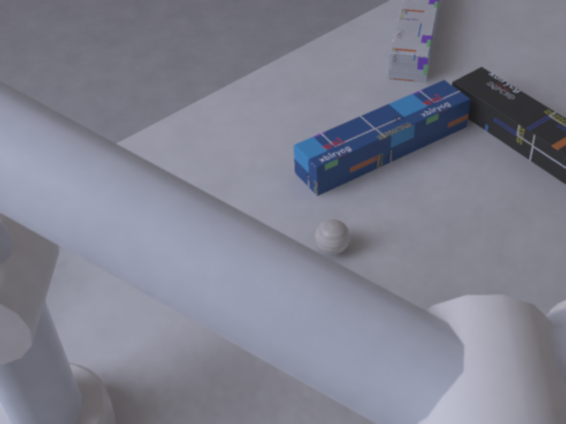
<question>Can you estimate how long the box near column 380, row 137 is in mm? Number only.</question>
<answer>204</answer>
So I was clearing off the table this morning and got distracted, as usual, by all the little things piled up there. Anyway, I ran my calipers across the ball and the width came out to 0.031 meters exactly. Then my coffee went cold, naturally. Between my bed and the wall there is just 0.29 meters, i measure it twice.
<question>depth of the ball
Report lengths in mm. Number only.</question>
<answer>778</answer>
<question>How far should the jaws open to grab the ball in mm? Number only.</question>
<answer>31</answer>
